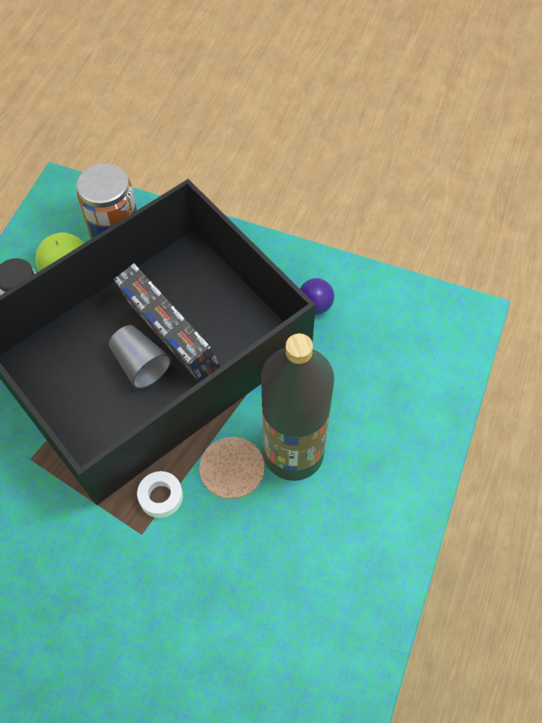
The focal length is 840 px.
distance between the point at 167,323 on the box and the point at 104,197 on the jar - 8.5 inches.
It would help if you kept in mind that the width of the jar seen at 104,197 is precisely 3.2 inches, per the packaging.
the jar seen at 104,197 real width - 3.2 inches.
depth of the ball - 50.1 inches.
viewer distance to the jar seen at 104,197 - 48.8 inches.
